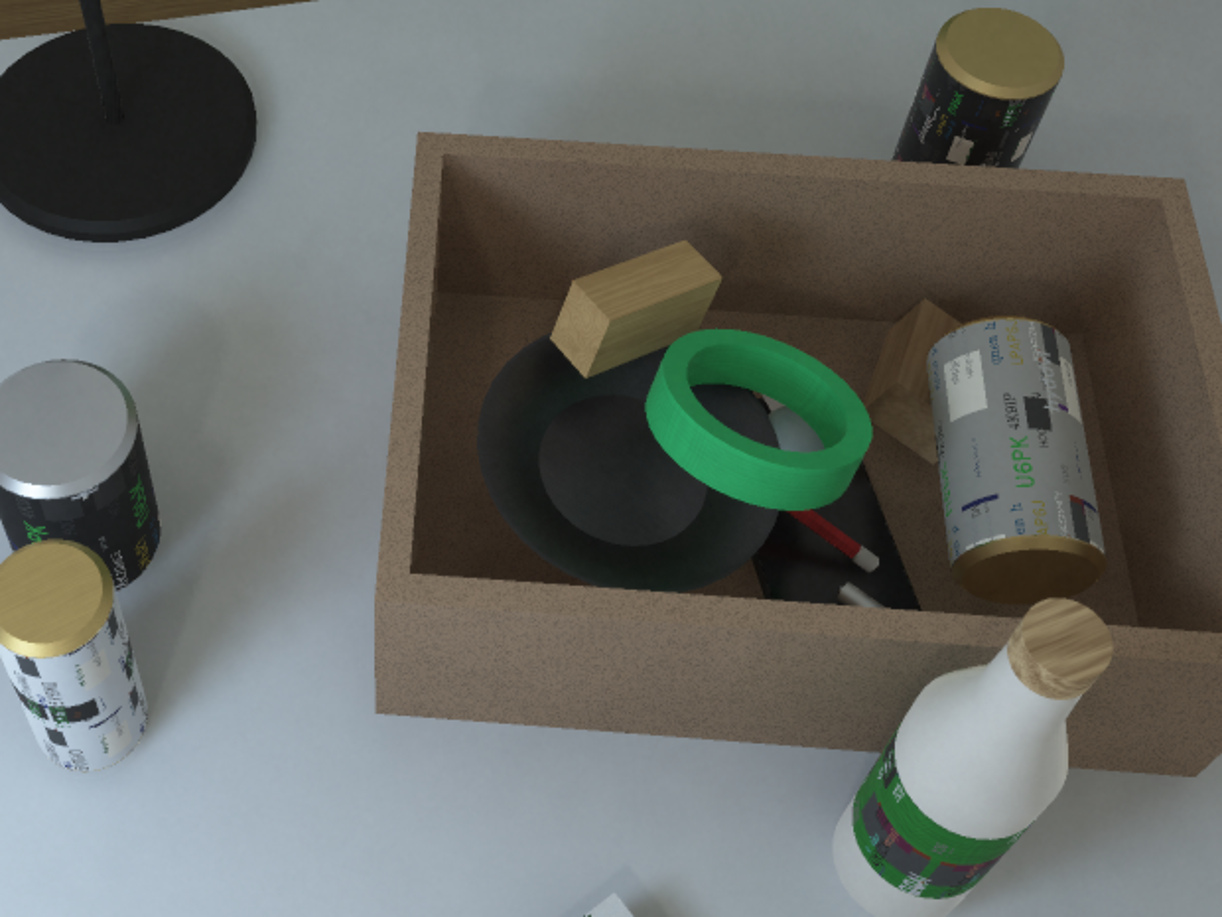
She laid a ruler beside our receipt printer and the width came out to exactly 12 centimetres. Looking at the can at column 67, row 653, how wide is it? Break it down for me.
Distance ≈ 70.2 cm
Edge pixels: (12, 679), (125, 631)
Size in the image = √((125 − 12)² + (679 − 631)²) = 123 px
Focal length ≈ 1700 px
Real size = distance × size in the image ÷ focal length = 70.2 × 123 ÷ 1700 = 5.1 cm
